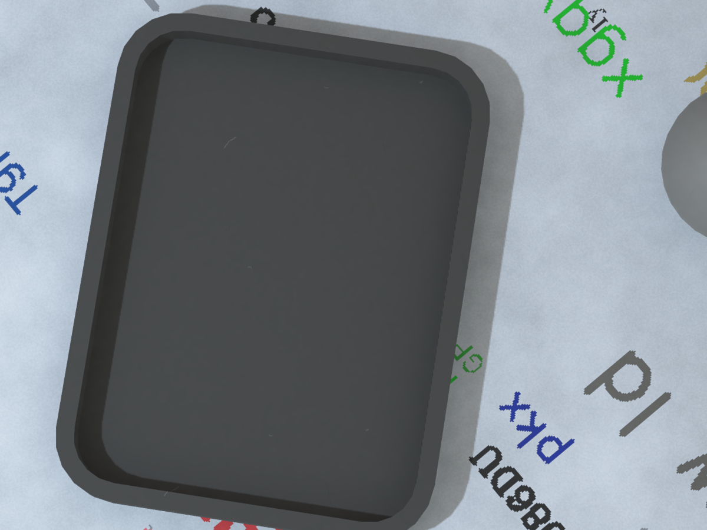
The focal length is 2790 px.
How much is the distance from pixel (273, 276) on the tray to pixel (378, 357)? That's roughly 5.6 centimeters.
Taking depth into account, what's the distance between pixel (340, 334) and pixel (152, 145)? That's roughly 11.3 centimeters.
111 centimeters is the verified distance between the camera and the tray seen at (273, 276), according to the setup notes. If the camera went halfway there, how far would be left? Going by the figure you gave, it's 55.5 centimeters.
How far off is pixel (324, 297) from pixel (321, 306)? 0.4 centimeters
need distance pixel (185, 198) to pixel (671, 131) I get 19.5 centimeters.
